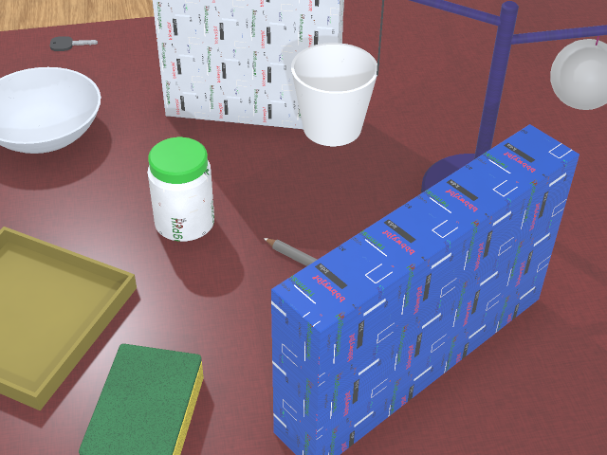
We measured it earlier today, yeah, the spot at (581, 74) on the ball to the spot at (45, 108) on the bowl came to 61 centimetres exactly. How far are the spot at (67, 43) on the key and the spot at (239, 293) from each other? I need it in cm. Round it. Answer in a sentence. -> It comes to 49 centimetres.
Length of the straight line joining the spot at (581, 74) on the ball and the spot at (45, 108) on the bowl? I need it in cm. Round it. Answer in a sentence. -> I get 61 centimetres.
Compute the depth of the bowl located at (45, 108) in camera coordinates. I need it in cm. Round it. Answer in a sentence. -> The camera is 112 centimetres from the bowl located at (45, 108).
